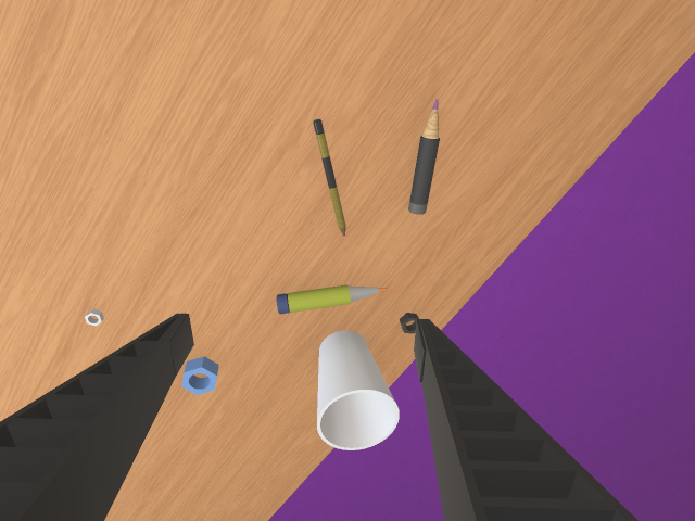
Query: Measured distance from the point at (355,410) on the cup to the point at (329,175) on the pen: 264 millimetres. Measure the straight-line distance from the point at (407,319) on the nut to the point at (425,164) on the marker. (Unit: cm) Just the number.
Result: 18.8
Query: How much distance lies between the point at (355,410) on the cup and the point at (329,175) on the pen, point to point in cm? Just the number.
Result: 26.4
